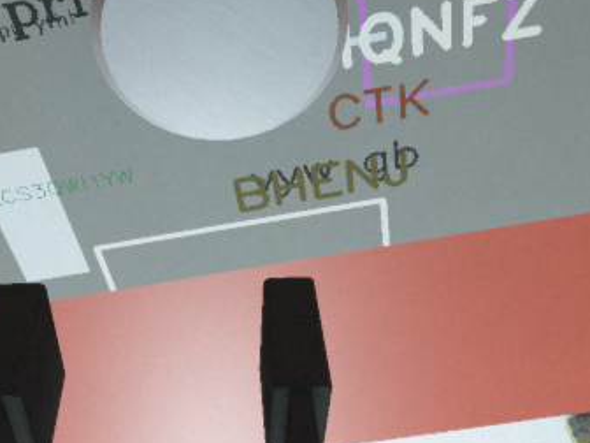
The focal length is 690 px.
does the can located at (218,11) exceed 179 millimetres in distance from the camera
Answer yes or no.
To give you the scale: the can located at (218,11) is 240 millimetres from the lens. yes
